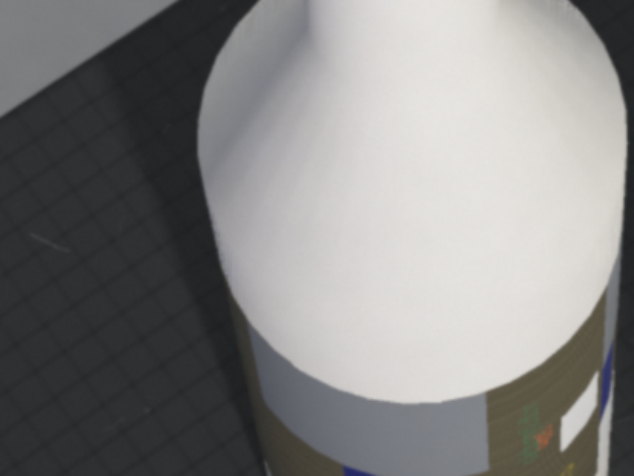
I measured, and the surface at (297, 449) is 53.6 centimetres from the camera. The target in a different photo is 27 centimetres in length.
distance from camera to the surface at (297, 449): 53.6 centimetres.
